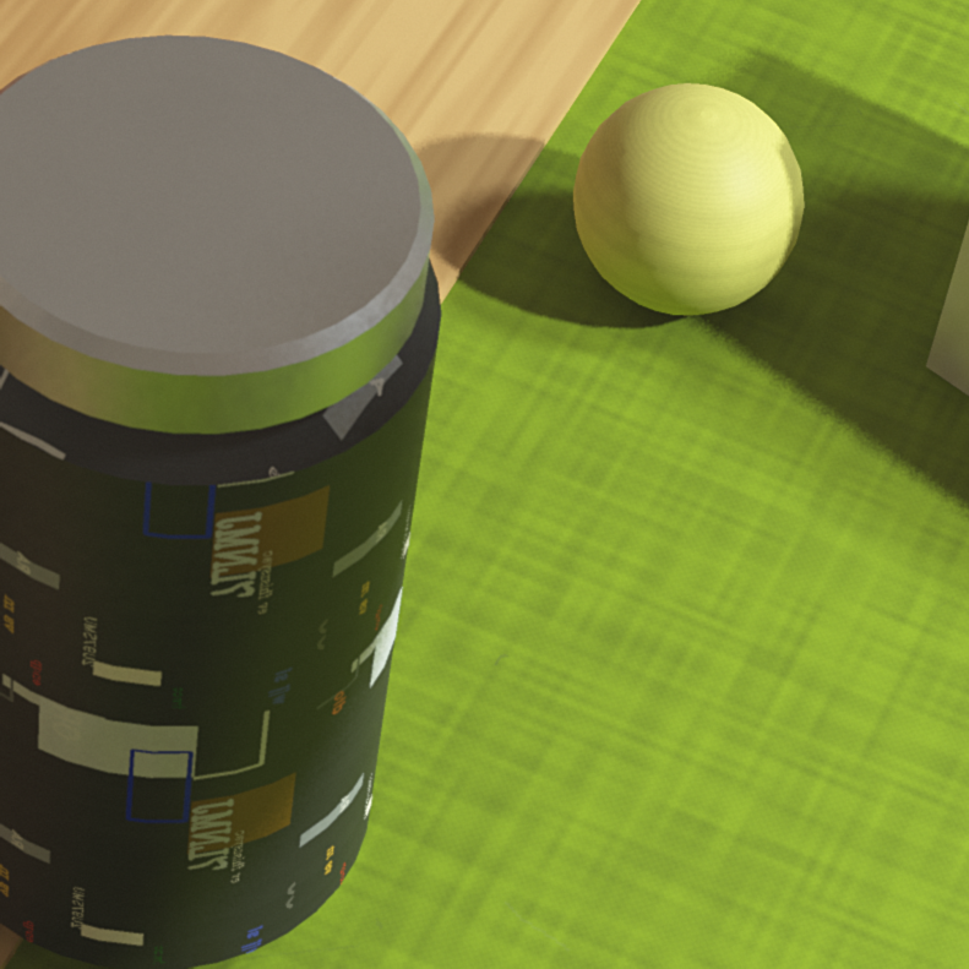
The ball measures 0.042 m across.
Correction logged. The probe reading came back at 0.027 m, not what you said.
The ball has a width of 0.027 m.
